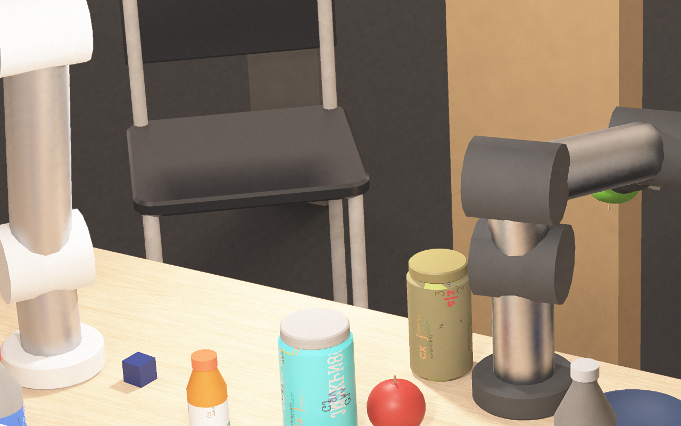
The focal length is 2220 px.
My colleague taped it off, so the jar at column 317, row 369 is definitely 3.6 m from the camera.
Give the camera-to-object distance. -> 3.6 m
